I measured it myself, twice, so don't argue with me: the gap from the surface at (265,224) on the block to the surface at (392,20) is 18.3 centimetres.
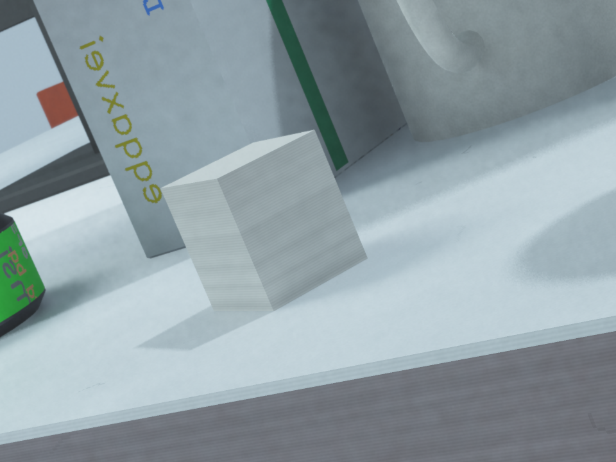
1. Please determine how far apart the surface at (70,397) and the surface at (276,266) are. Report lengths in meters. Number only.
0.069
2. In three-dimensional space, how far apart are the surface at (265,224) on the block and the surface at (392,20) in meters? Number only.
0.183
